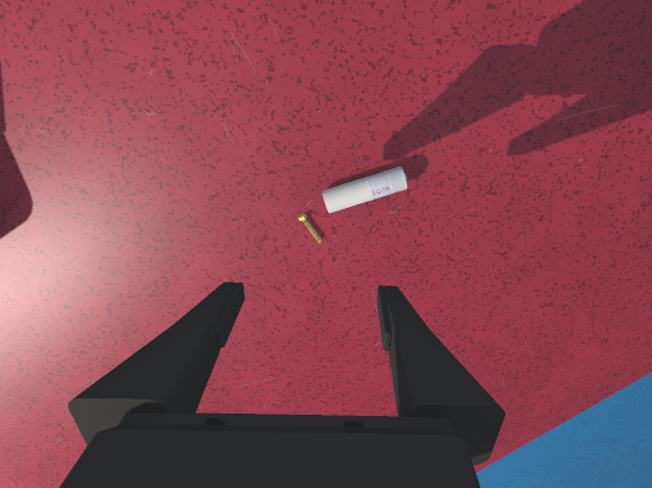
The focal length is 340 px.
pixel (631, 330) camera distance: 0.275 m.
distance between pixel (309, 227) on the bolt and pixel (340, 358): 0.122 m.
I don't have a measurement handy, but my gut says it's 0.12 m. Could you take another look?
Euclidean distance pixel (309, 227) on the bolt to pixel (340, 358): 0.122 m.
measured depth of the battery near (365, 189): 0.196 m.
